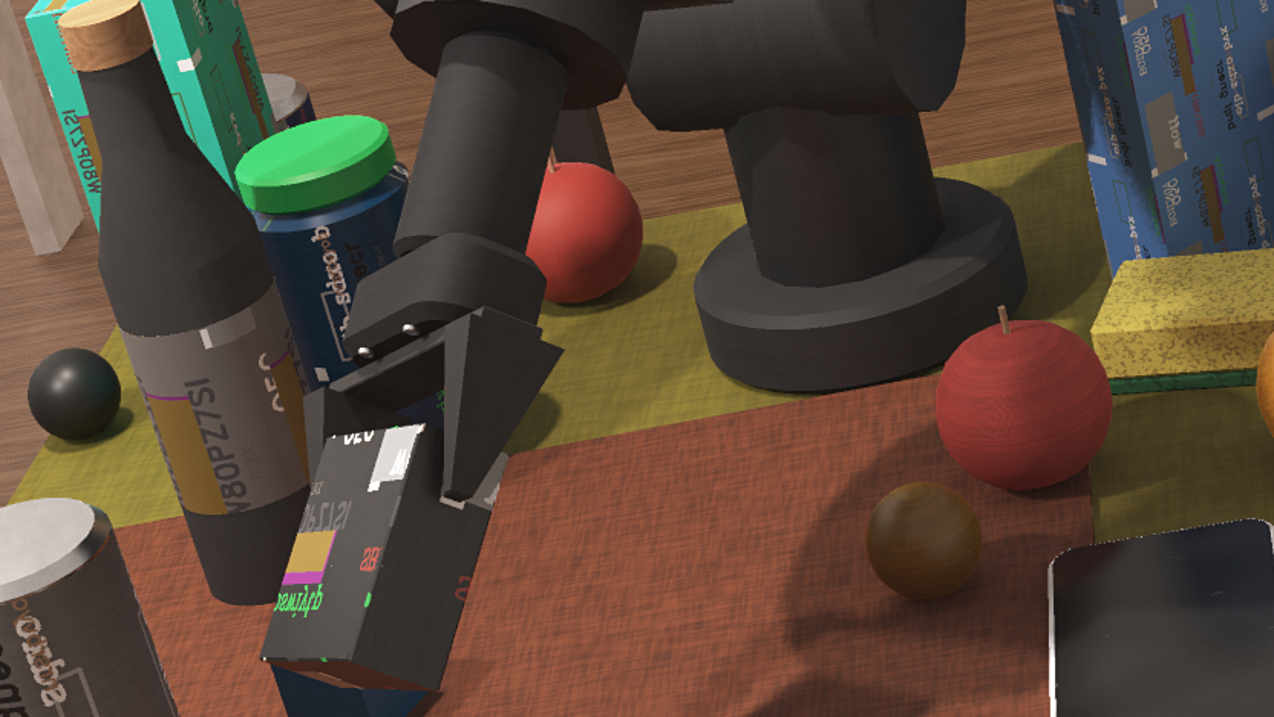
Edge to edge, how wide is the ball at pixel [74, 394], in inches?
1.5

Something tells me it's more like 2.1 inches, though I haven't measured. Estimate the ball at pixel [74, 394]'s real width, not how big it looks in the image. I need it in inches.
1.5

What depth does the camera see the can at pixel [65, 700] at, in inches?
42.6

